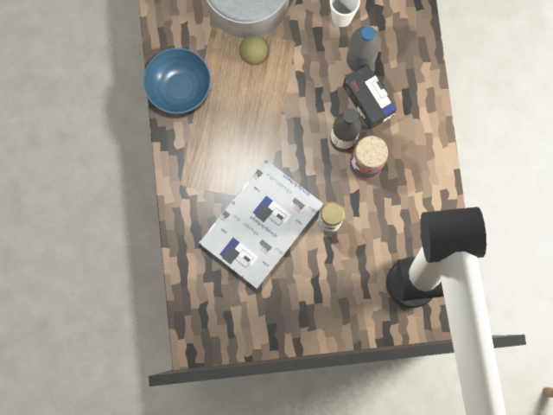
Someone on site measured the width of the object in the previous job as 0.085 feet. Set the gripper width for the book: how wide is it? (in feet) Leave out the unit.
0.5

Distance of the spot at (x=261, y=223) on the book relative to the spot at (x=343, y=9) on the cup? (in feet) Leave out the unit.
1.8

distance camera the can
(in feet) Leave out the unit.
6.6

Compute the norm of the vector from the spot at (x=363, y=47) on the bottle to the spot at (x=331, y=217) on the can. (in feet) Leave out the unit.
1.2

